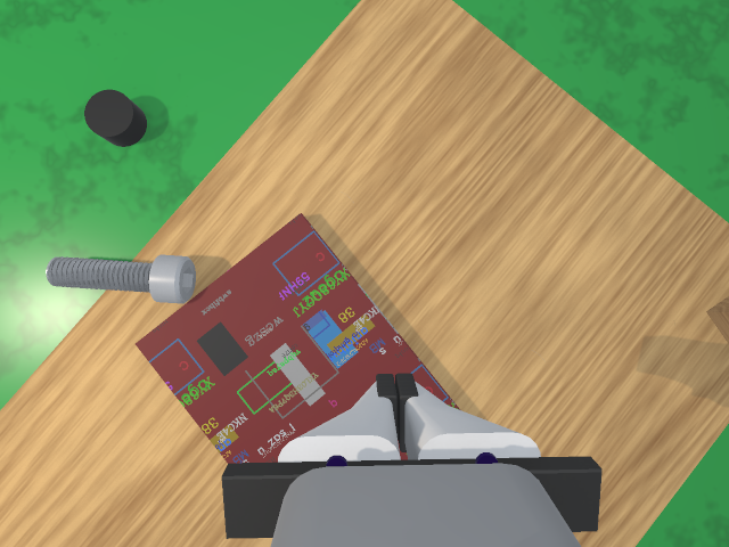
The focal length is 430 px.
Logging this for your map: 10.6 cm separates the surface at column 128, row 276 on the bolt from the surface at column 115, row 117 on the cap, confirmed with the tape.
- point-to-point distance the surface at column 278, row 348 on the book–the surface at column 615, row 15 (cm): 33.7
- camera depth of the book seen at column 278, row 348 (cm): 27.9
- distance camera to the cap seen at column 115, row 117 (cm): 28.1
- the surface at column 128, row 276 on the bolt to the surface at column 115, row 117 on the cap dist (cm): 10.6
